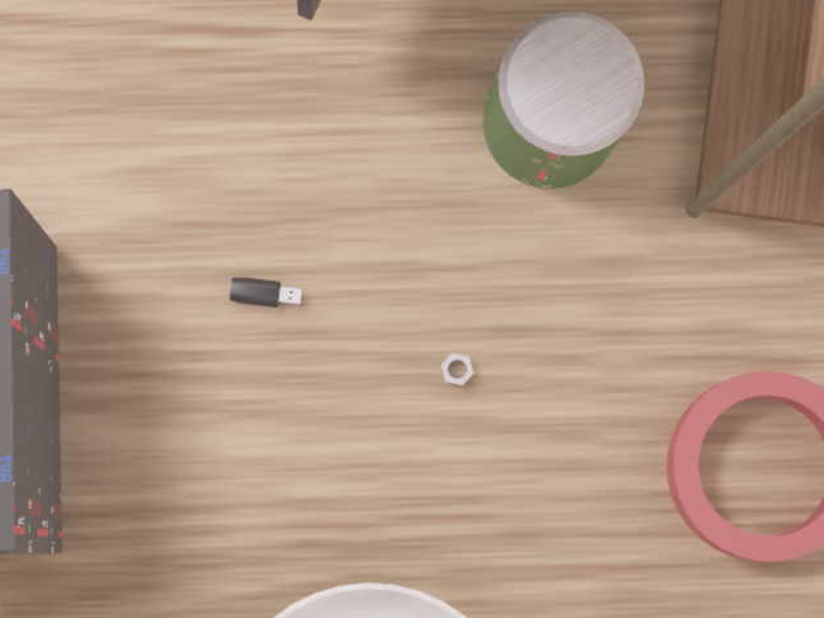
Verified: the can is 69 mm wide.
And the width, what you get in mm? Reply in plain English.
From what you told me, 69 mm.

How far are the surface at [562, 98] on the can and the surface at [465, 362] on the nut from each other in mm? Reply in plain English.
161 mm

